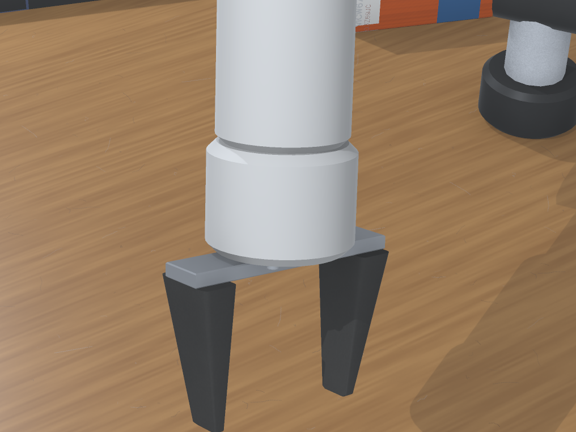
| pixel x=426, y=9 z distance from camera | 1125 millimetres. |
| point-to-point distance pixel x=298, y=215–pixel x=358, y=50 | 548 millimetres. |
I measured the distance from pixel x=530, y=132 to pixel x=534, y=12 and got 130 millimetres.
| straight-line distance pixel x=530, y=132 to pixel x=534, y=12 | 130 millimetres. |
